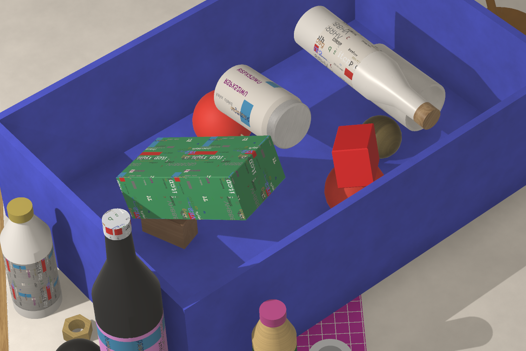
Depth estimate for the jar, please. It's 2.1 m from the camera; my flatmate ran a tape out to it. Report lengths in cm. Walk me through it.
Distance ≈ 210.0 cm (from the question)
So the depth is 210.0 cm.
